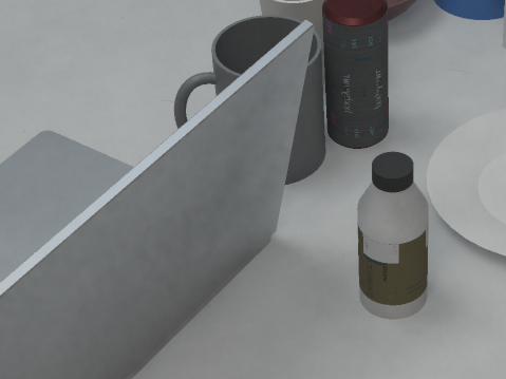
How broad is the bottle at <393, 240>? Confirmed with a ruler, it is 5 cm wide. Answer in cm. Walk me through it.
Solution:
Real size = 5.0 cm, as given
Answer: 5.0 cm
